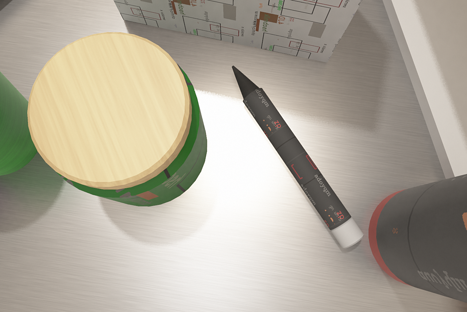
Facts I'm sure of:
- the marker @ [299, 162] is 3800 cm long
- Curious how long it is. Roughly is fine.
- 3800 cm can't be right. It looks like about 15 cm.
